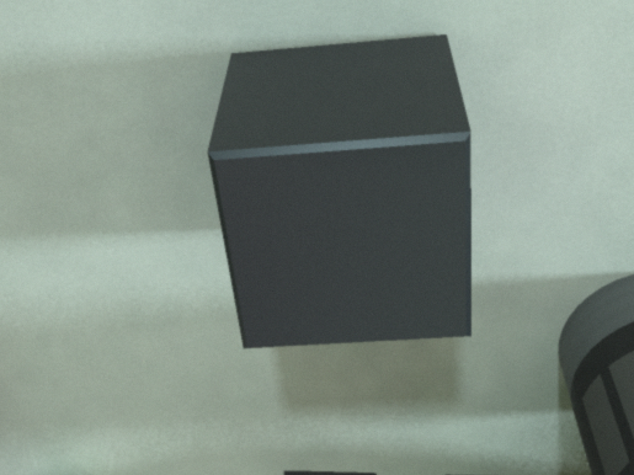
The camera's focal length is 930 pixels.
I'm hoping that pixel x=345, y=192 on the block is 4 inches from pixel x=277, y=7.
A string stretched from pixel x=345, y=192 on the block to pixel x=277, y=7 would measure 1.8 inches.
